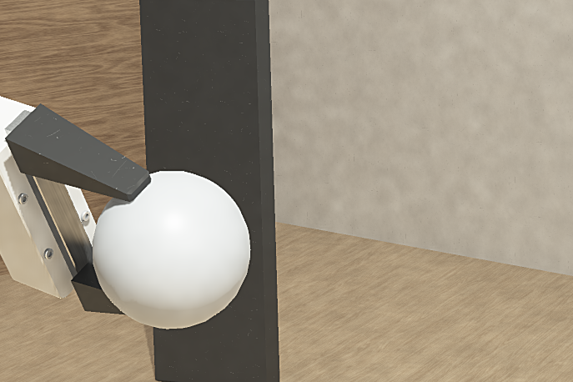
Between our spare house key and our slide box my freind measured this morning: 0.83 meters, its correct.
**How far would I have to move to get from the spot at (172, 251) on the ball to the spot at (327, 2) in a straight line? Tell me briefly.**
4.15 meters or so.

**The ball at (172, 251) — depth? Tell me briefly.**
Around 0.83 meters.

